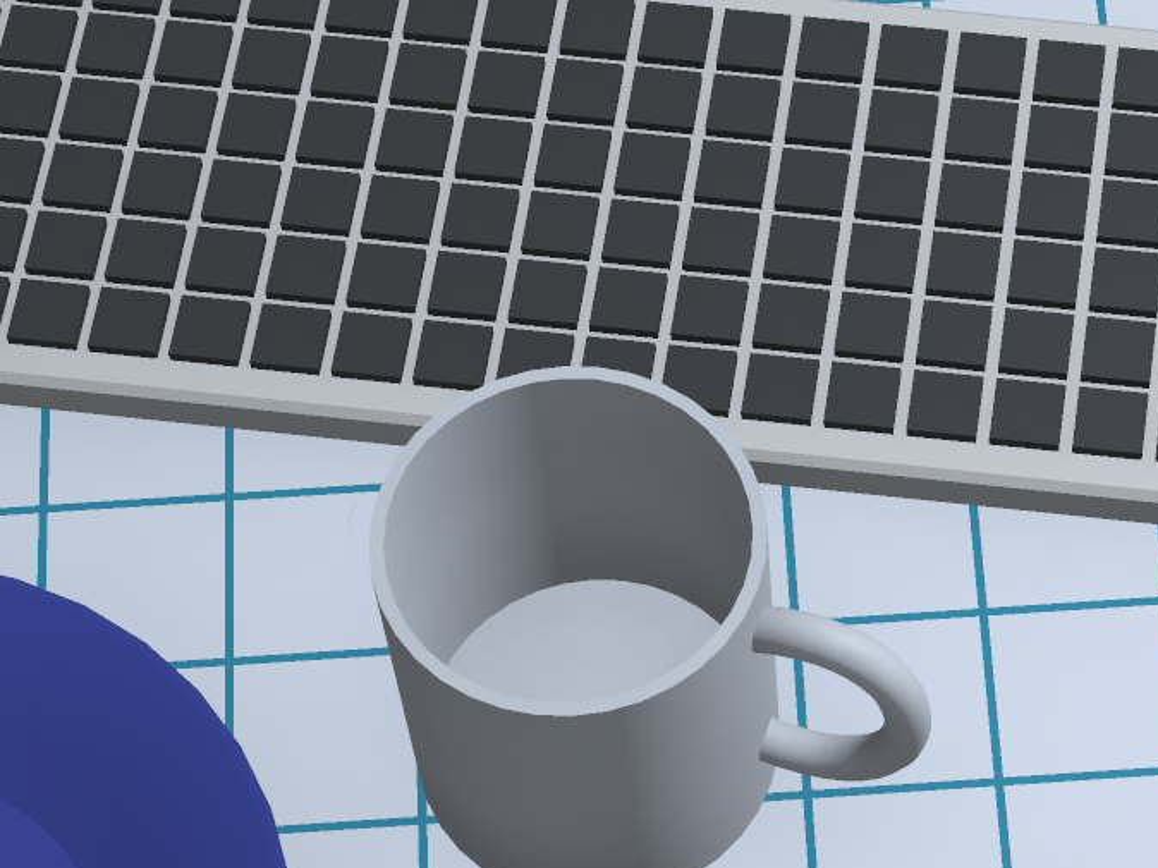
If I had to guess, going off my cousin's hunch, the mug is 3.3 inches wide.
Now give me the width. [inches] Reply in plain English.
Something like 3.5 inches.
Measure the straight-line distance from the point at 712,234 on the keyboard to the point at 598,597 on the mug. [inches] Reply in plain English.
Close to 3.7 inches.
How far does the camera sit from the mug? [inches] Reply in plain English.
Close to 36.8 inches.
